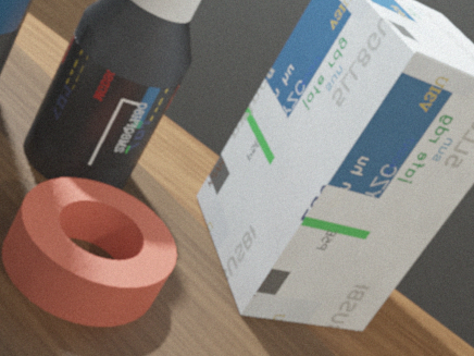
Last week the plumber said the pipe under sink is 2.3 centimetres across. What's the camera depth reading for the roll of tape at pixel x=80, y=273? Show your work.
Physical size ≈ 5.5 cm
Edges: (15, 216), (160, 289)
Size in the image = sqrt((160 - 15)^2 + (289 - 216)^2) = 162 px
Focal length ≈ 760 px
Distance = focal length * physical size / size in the image = 760 * 5.5 / 162 = 25.8 cm
